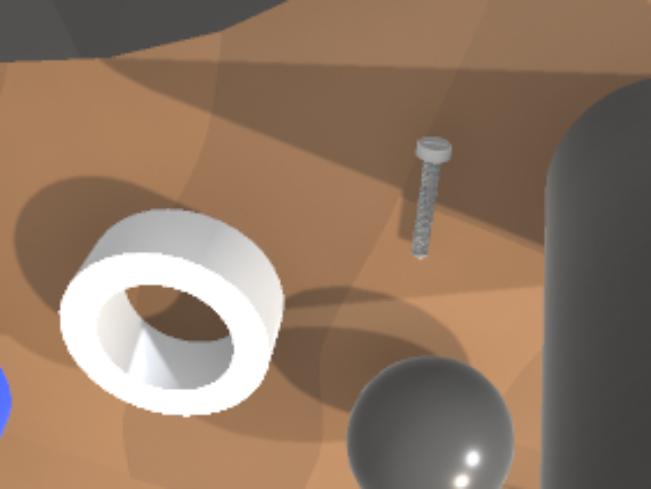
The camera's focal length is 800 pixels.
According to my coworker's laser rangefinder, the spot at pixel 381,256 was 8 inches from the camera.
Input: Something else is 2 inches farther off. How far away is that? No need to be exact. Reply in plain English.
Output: It works out to 10 inches.
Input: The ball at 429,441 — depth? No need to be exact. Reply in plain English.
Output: 7 inches.
